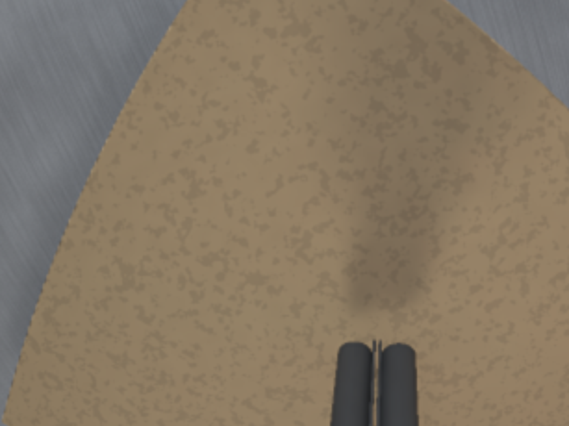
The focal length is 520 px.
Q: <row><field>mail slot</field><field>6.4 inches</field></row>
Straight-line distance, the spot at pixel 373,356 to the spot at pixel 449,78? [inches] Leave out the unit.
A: 3.2
